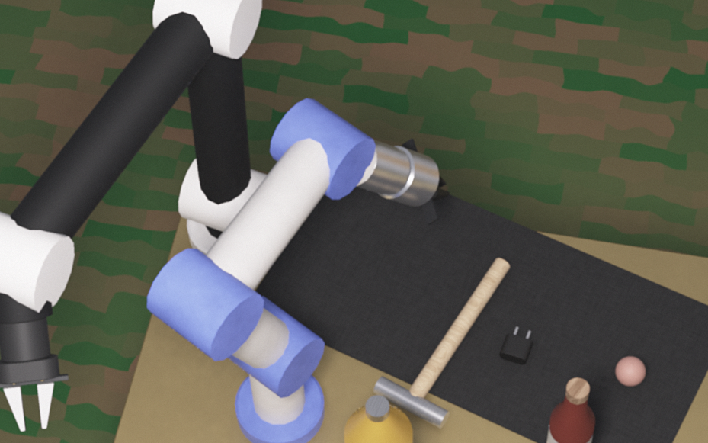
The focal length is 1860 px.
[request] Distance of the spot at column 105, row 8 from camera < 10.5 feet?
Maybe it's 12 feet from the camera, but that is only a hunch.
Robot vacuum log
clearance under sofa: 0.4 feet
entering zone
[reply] No.
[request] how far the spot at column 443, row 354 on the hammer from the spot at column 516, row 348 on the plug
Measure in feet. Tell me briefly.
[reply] About 0.3 feet.
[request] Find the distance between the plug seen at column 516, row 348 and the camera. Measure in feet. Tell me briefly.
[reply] Depth: 8.8 feet.
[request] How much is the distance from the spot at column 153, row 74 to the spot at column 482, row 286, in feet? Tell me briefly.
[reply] roughly 2.1 feet
